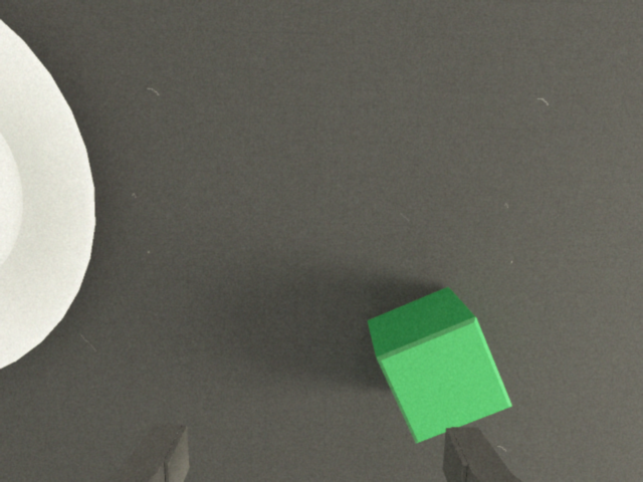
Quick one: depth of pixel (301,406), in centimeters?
24.6 centimeters
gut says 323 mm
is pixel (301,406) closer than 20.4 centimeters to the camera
No
